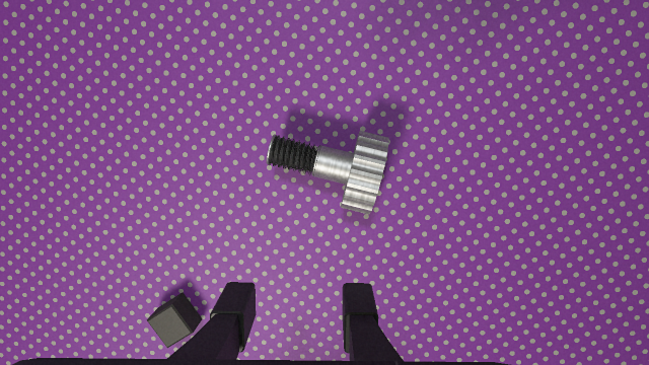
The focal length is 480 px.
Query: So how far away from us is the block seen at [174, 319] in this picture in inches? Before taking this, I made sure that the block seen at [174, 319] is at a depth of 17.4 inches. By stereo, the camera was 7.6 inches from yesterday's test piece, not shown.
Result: The stated value is 17.4 inches.
